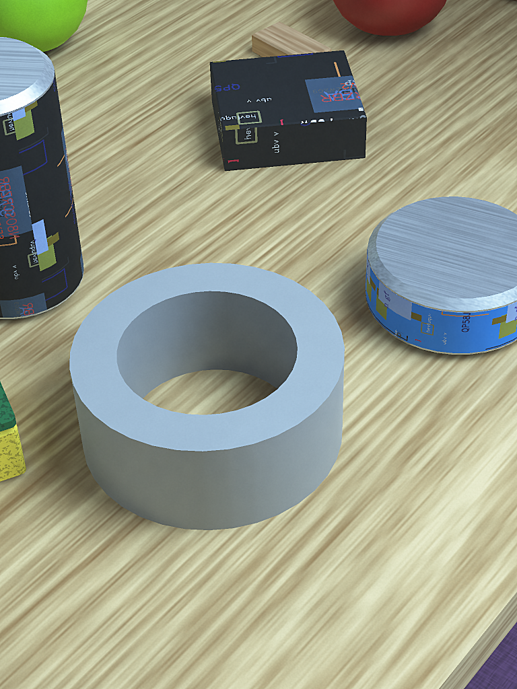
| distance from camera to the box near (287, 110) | 722 millimetres |
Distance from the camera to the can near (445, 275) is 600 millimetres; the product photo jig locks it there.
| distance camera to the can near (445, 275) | 600 millimetres |
